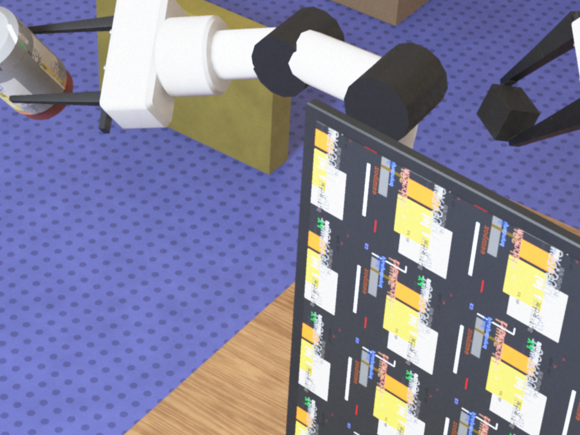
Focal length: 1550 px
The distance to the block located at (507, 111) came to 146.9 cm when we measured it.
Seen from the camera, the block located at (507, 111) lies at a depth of 146.9 cm.
